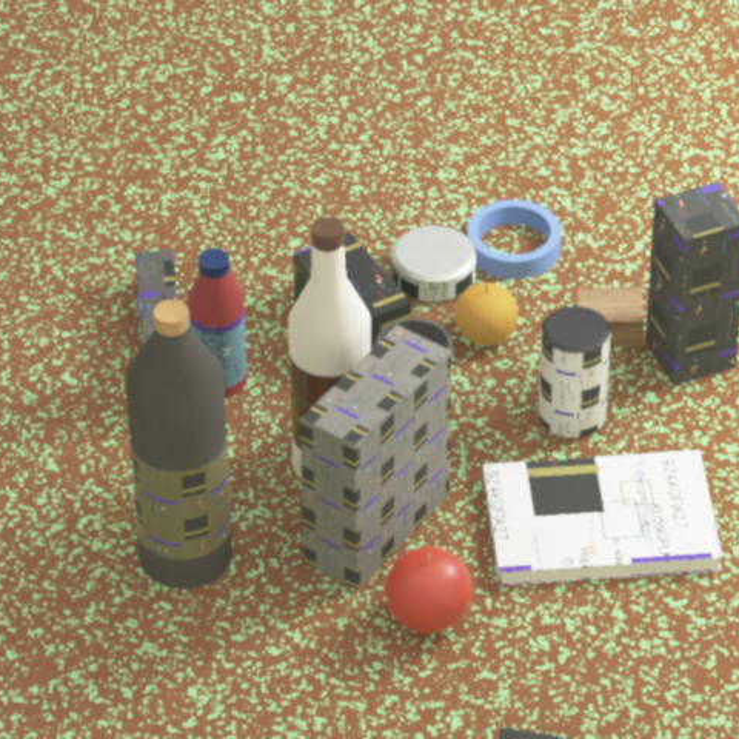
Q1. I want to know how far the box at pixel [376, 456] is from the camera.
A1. 10.7 feet

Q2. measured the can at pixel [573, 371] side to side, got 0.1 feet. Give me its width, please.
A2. 0.1 feet

